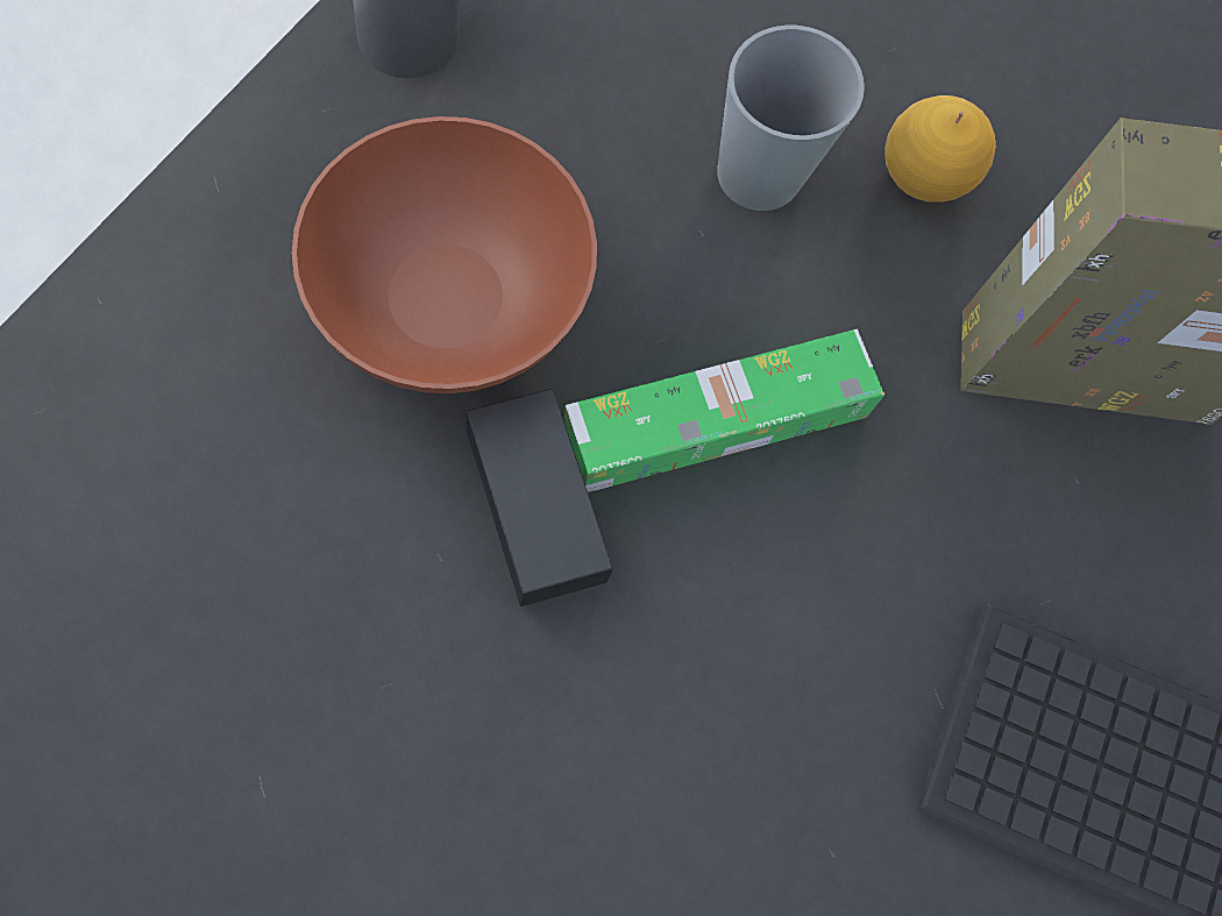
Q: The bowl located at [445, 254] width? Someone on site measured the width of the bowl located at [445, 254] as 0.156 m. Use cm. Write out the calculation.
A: Actual span = 15.6 cm (as stated)
So the width is 15.6 cm.
